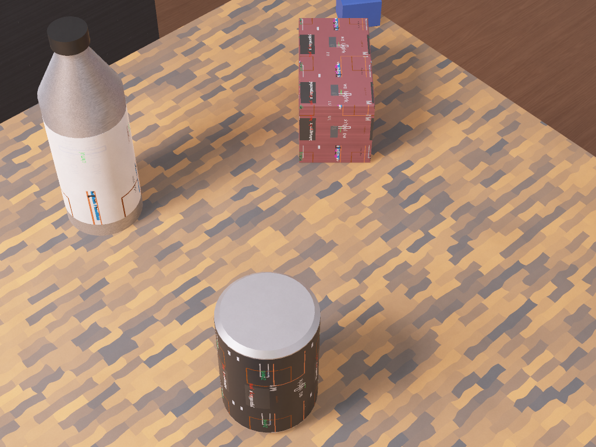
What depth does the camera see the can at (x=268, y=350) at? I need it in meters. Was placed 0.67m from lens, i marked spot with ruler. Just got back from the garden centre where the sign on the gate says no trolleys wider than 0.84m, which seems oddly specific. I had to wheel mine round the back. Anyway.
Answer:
0.67m
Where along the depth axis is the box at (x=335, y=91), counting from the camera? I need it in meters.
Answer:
0.89m
